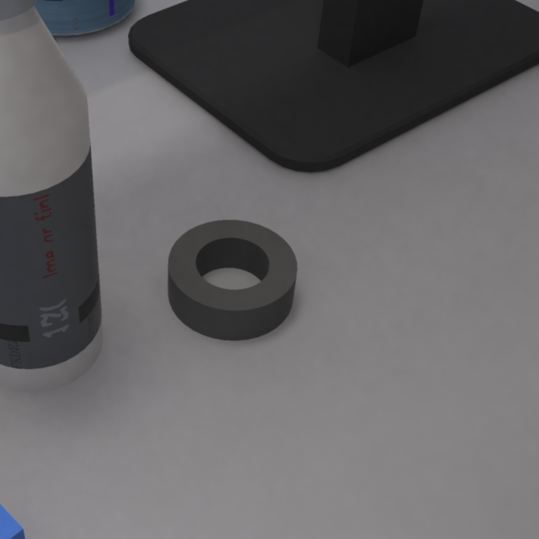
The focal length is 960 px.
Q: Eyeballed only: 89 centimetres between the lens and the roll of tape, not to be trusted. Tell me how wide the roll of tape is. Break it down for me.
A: Depth ≈ 40.9 cm
Endpoints: (168, 278), (295, 282)
Apparent span = √((295 - 168)² + (282 - 278)²) = 127 px
Real span = depth × apparent span / focal length = 40.9 × 127 / 960 = 5.4 cm
